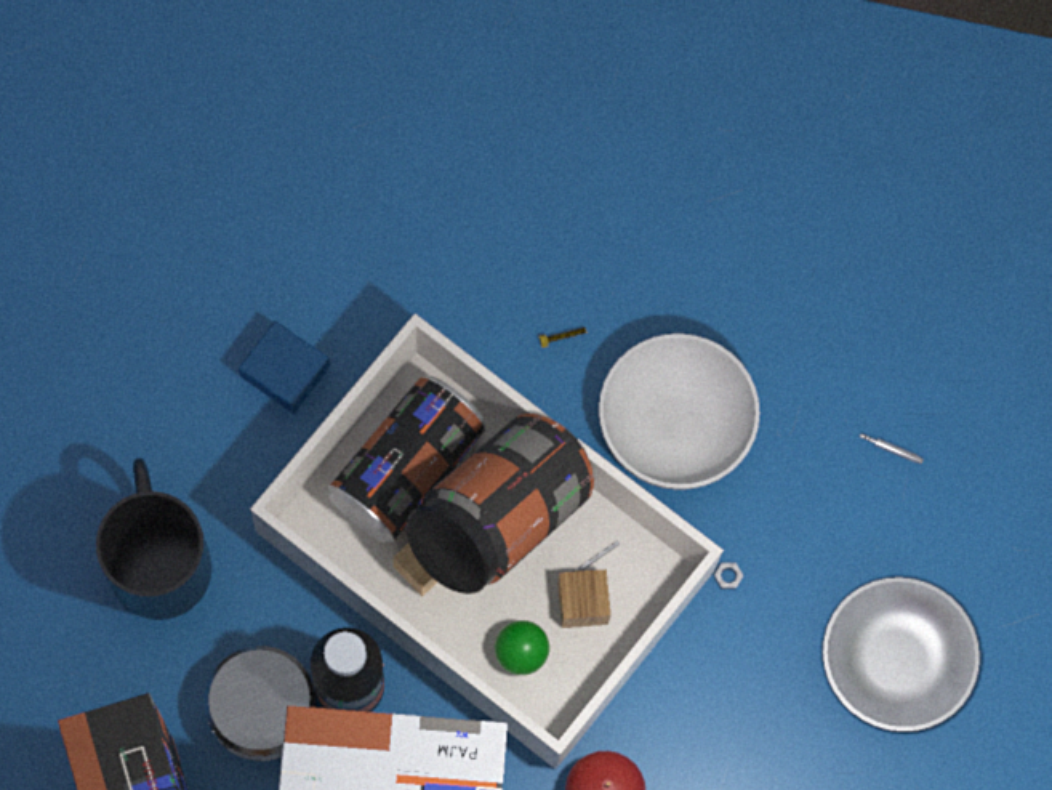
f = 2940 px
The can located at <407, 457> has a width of 0.06 m.
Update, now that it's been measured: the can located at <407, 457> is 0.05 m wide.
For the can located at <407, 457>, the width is 0.05 m.
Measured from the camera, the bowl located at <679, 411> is 1.85 m away.
